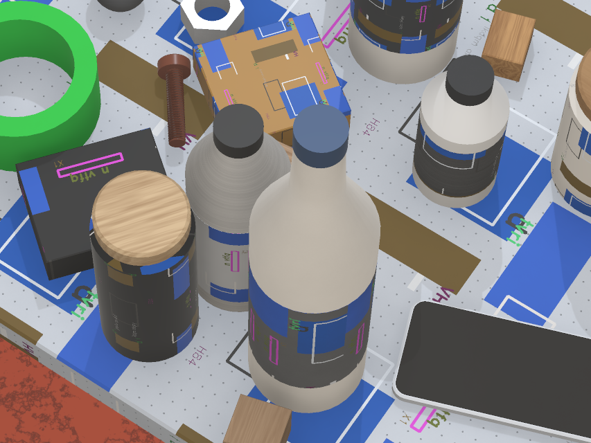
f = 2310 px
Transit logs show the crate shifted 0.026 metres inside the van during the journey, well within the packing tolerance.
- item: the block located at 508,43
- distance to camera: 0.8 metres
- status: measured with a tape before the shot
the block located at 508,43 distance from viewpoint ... 0.8 metres.
